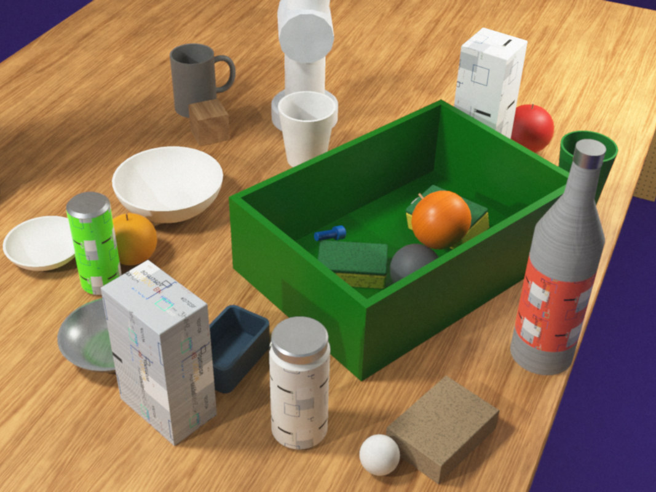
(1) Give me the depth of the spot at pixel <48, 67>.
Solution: around 1.665 meters
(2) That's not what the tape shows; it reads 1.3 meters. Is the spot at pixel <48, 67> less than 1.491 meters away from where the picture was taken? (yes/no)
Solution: yes
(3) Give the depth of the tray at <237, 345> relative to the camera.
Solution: around 0.899 meters
